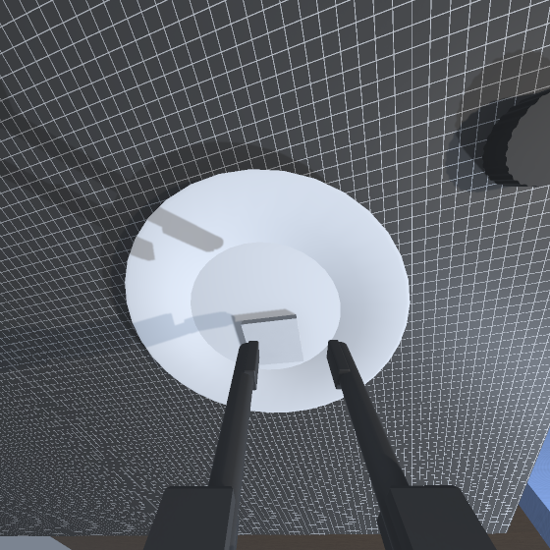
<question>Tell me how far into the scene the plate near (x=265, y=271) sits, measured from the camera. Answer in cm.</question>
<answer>It's 18.6cm away.</answer>
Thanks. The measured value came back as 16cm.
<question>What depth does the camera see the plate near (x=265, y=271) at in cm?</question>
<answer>16cm.</answer>
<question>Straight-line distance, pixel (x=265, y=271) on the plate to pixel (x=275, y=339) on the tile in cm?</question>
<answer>Straight line: 6.2cm.</answer>
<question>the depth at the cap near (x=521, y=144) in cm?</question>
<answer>10.9cm from the camera.</answer>
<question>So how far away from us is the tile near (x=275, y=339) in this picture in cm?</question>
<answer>The depth is 17.9cm.</answer>
